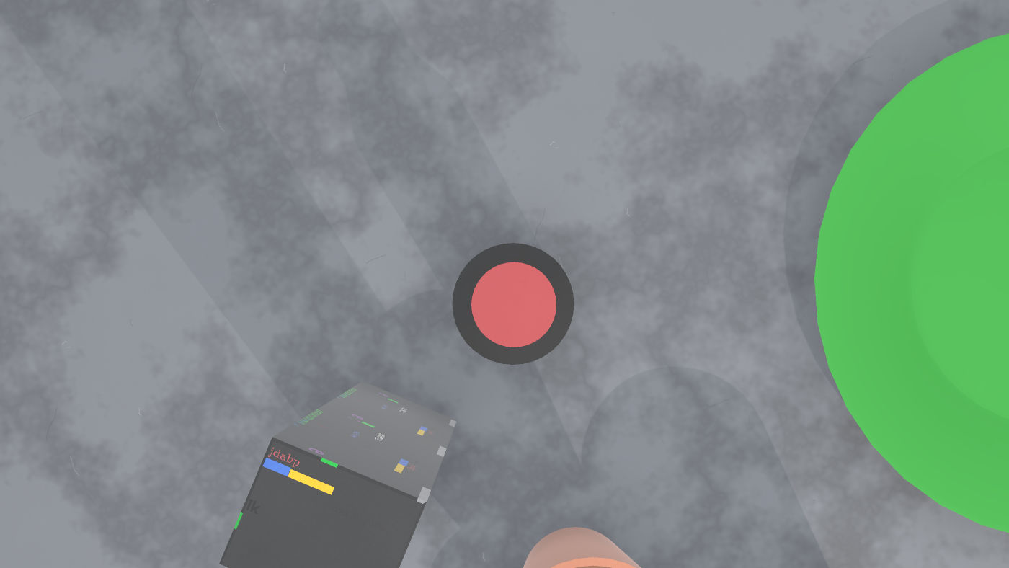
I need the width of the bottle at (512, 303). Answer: 4.5 cm
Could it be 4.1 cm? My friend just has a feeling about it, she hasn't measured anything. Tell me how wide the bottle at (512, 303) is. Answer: 4.5 cm
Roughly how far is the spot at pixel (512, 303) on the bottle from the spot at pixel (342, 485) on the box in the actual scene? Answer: 10.5 cm
